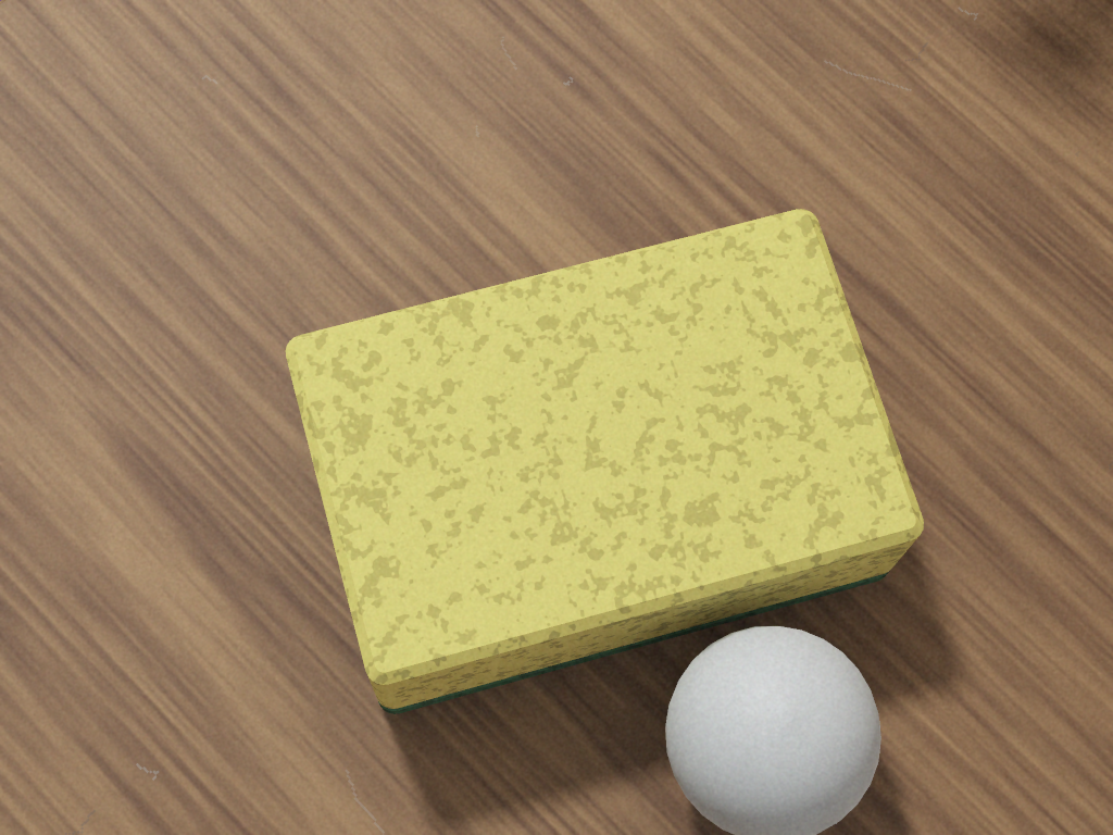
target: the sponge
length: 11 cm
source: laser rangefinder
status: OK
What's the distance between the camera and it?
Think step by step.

Physical size ~ 11.0 cm, as given
Edges: (330, 529), (875, 384)
Size in the image = sqrt((875 - 330)**2 + (529 - 384)**2) = 564 px
Focal length ~ 1870 px
Distance from the camera = focal length * physical size / size in the image = 1870 * 11.0 / 564 = 36.5 cm
